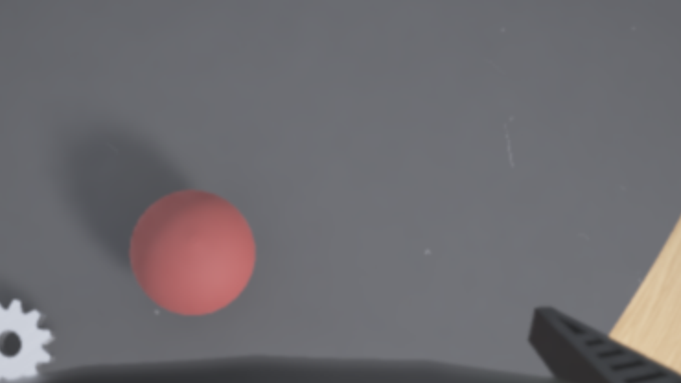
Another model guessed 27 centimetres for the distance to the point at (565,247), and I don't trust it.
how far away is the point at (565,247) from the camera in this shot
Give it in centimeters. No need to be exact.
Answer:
34 centimetres.
